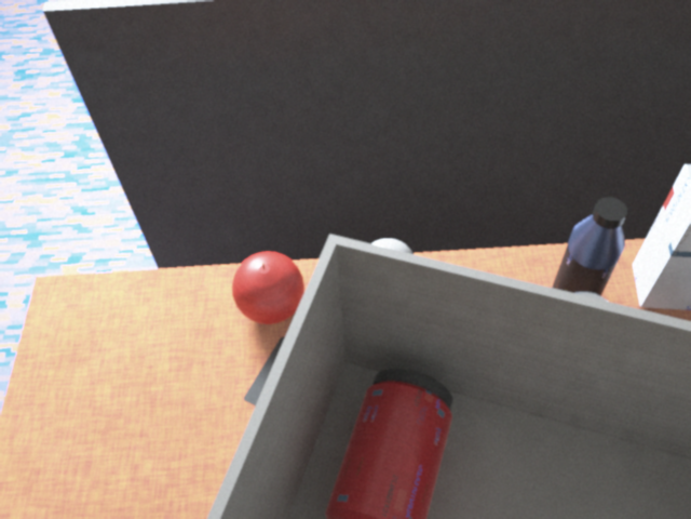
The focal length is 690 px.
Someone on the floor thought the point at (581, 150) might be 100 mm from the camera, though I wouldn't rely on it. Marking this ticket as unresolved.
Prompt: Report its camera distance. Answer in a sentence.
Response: Its depth is about 1217 mm.

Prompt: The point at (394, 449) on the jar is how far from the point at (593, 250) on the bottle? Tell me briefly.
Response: About 284 mm.

